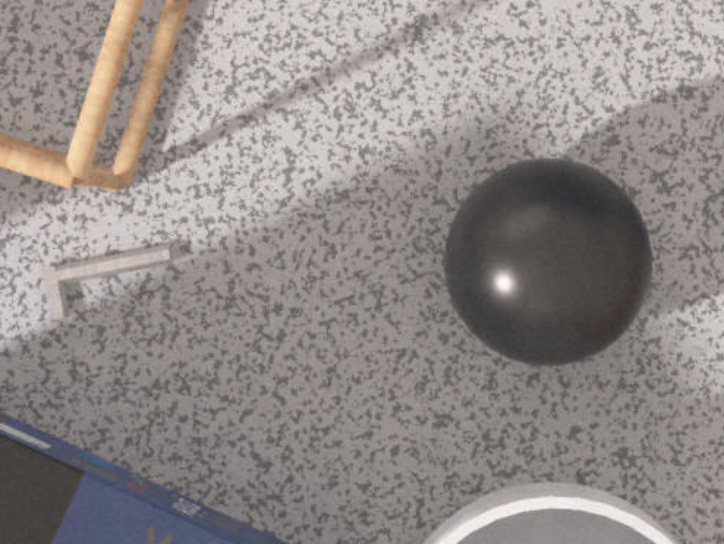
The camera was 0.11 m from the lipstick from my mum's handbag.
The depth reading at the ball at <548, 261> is 1.43 m.
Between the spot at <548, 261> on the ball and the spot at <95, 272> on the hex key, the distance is 0.13 m.
